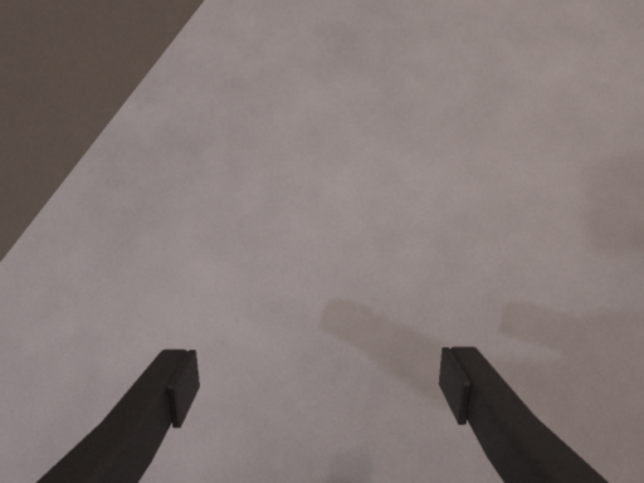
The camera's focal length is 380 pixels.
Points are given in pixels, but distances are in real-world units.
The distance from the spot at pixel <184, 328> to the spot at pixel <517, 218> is 176 millimeters.
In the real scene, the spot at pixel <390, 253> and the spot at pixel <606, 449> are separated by 122 millimeters, point to point.
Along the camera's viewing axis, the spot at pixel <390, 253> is 191 millimeters out.
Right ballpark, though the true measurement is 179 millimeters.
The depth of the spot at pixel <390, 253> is 179 millimeters.
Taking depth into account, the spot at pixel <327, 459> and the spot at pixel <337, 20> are 229 millimeters apart.
